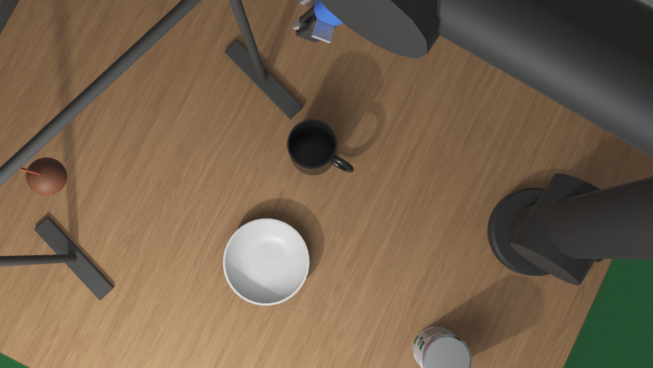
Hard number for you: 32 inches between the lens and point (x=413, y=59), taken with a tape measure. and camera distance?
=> You said it's 32 inches.
